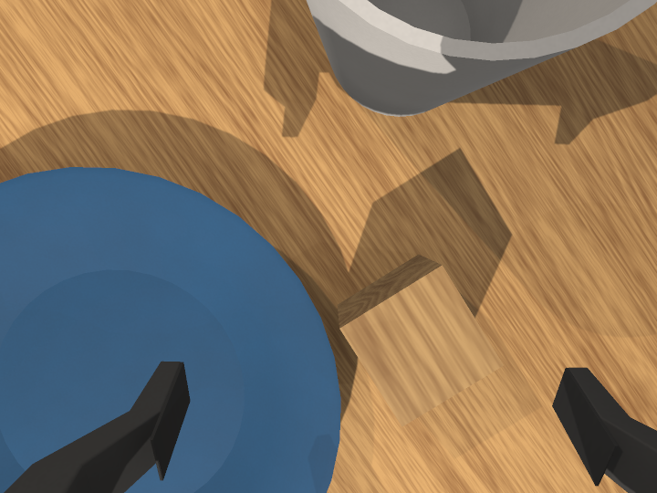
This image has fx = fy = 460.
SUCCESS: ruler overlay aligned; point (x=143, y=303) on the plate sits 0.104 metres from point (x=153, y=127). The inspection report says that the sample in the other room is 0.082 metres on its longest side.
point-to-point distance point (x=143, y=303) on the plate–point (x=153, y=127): 0.104 metres
